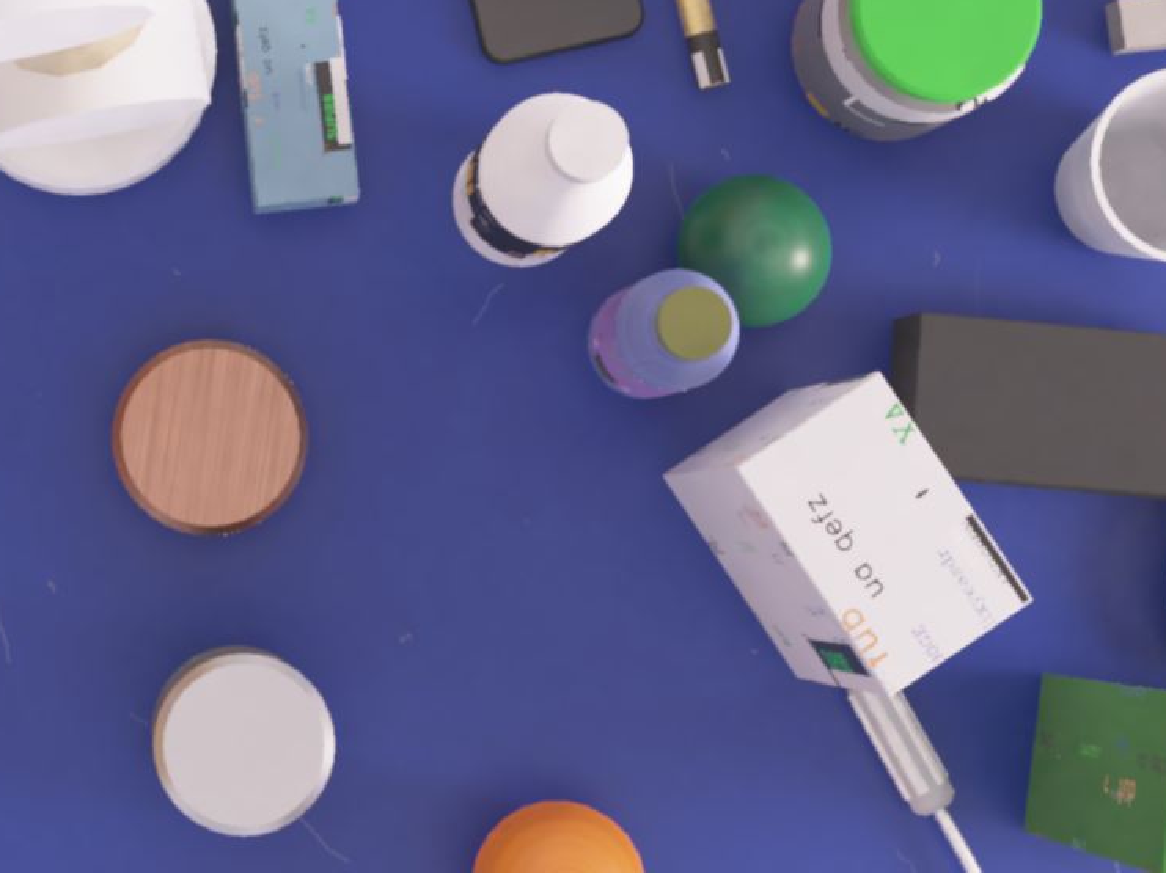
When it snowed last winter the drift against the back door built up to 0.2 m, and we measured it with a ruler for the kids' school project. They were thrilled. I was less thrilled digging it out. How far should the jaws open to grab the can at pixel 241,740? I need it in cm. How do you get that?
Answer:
Depth ≈ 140.9 cm
Opposite edges: (173, 674), (306, 807)
Apparent size = √((306 − 173)² + (807 − 674)²) = 188 px
Focal length ≈ 3450 px
Actual size = depth × apparent size ÷ focal length = 140.9 × 188 ÷ 3450 = 7.7 cm
